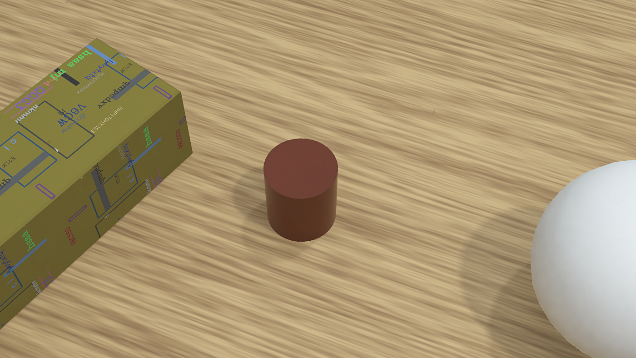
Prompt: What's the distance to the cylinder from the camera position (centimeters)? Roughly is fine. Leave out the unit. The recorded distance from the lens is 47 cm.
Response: 47

